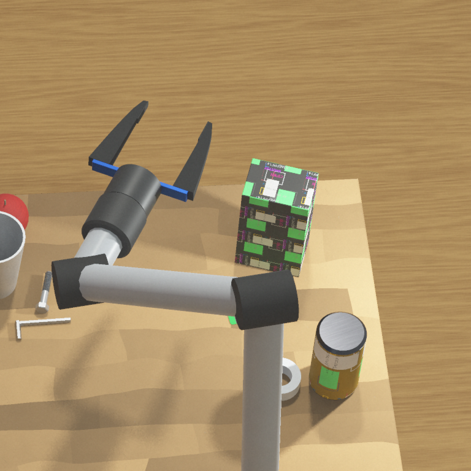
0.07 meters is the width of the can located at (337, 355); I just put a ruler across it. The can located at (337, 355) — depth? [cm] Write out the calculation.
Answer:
Physical size = 7.0 cm (your figure)
Opposite edges: (312, 351), (362, 360)
Size in pixels = √((362 − 312)² + (360 − 351)²) = 51 px
Focal length ≈ 2640 px
Depth = focal length × physical size / size in pixels = 2640 × 7.0 / 51 = 362.4 cm
